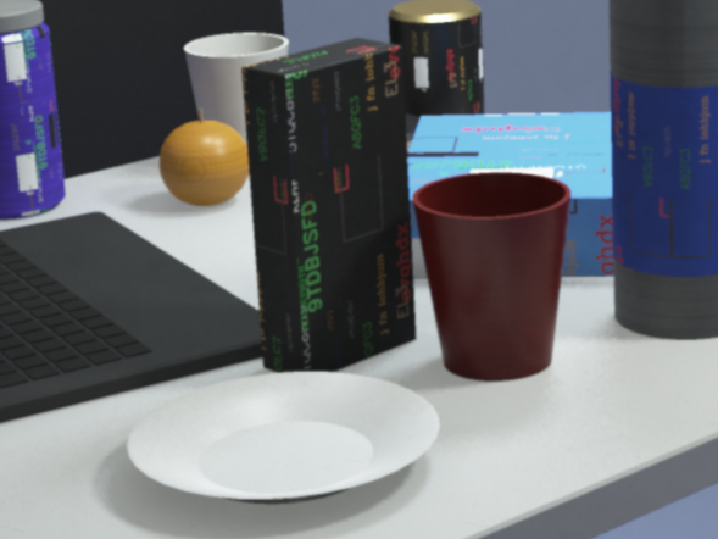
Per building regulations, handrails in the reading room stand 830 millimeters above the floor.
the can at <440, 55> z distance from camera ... 1601 millimeters
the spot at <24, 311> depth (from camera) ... 1294 millimeters
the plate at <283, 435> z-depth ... 1108 millimeters
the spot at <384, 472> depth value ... 1022 millimeters
